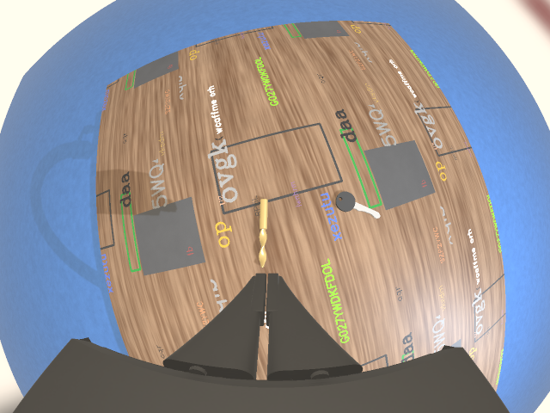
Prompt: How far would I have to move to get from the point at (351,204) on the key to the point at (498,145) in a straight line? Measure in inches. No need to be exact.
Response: Roughly 86 inches in a straight line.

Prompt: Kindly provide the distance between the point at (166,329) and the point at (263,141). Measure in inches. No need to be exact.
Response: I'd say 9 inches.

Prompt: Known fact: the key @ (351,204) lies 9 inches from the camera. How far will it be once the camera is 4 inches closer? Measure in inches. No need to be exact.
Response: That comes to 5 inches.

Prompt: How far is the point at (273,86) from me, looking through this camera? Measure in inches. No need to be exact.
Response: 10 inches from the camera.

